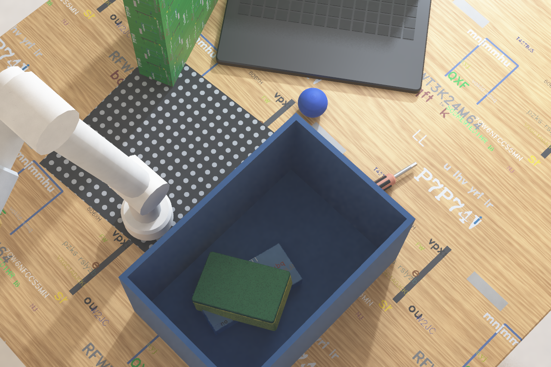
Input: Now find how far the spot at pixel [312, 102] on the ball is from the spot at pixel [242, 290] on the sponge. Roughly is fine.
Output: 29 cm
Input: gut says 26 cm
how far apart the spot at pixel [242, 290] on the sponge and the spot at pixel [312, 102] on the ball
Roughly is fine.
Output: 29 cm
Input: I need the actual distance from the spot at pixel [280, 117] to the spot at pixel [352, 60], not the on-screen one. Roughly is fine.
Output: 14 cm
